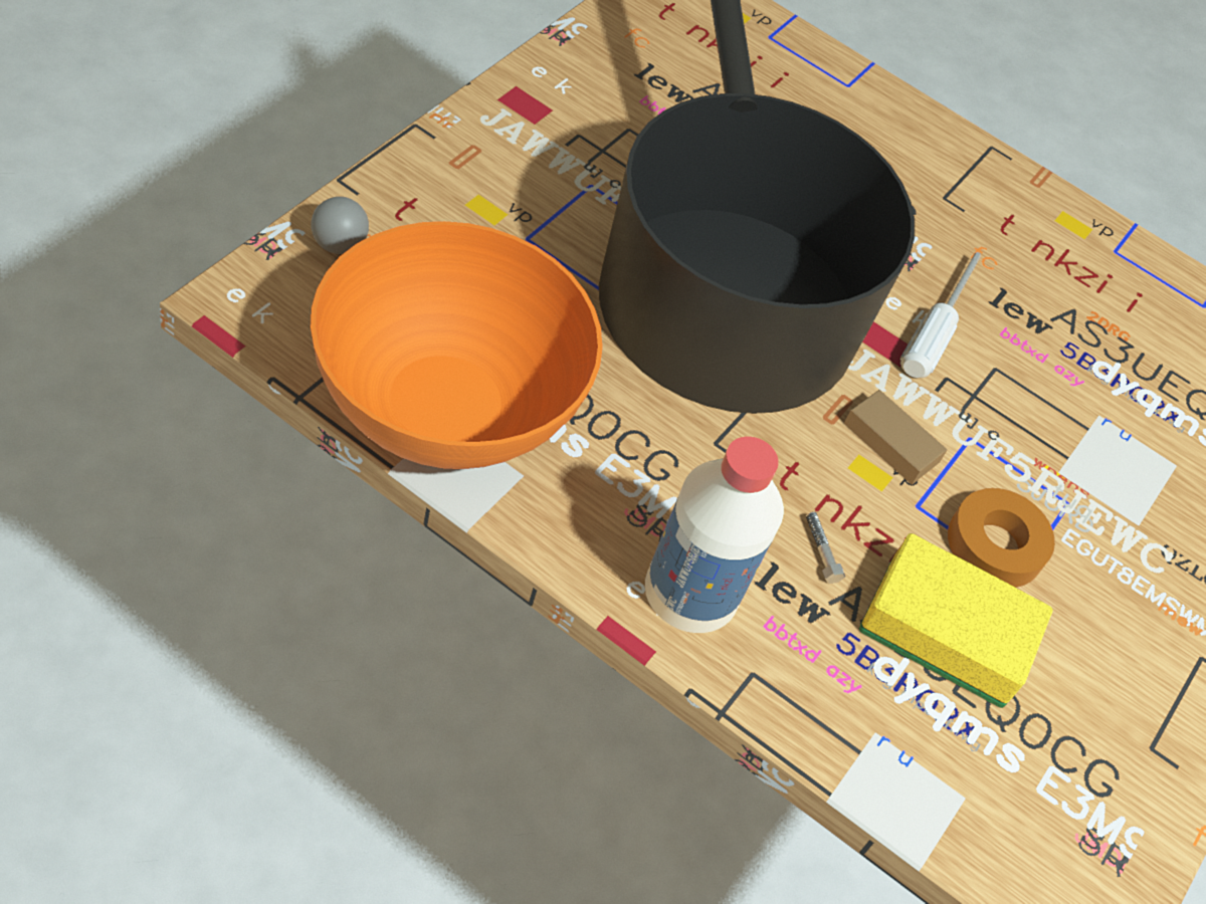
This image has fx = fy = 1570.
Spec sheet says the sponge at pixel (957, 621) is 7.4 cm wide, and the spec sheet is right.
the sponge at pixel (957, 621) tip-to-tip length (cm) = 10.6
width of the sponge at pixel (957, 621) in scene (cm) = 7.4
